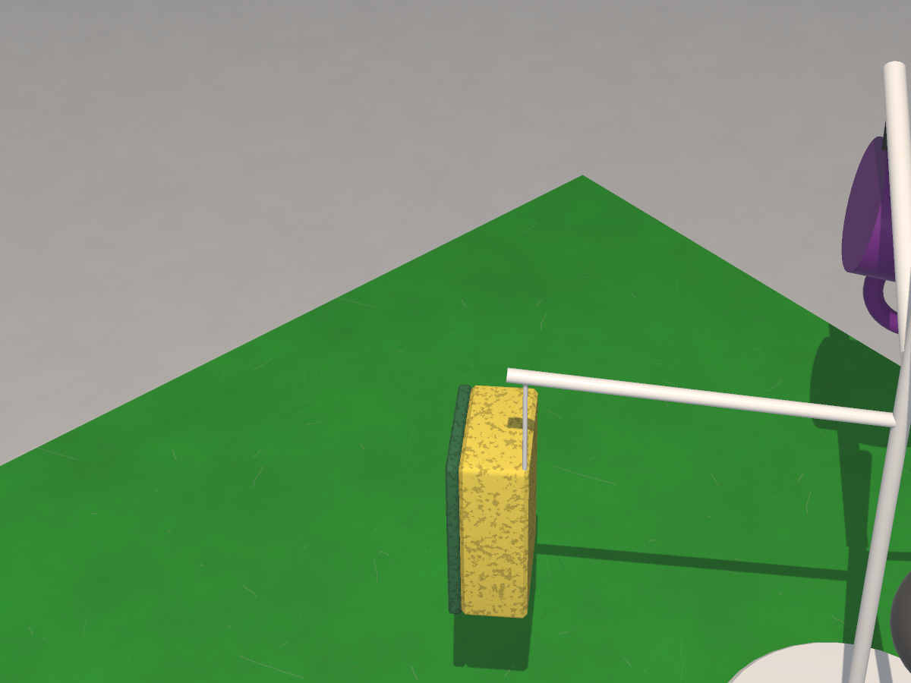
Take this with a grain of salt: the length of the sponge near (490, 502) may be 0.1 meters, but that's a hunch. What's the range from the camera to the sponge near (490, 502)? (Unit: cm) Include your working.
Physical span ≈ 11.0 cm
Endpoints: (488, 616), (492, 386)
Apparent span = sqrt((492 - 488)^2 + (616 - 386)^2) = 230 px
Focal length ≈ 1880 px
Depth = focal length * physical span / apparent span = 1880 * 11.0 / 230 = 89.9 cm
